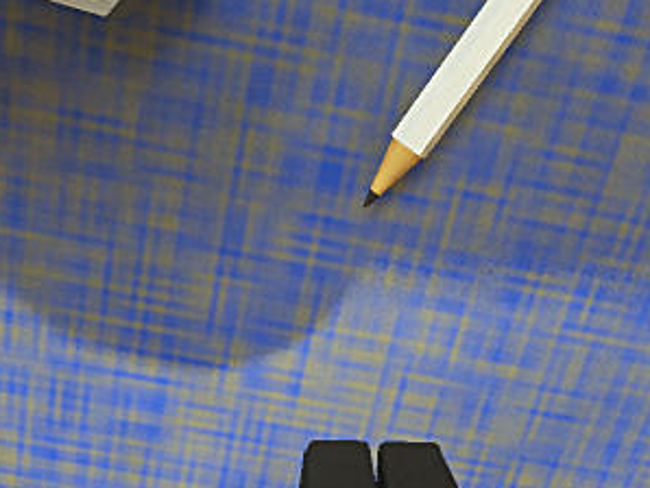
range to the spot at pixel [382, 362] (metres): 0.188
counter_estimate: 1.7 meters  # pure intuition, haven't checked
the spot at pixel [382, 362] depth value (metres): 0.188
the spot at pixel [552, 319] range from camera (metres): 0.187
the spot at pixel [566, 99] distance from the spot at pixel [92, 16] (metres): 0.102
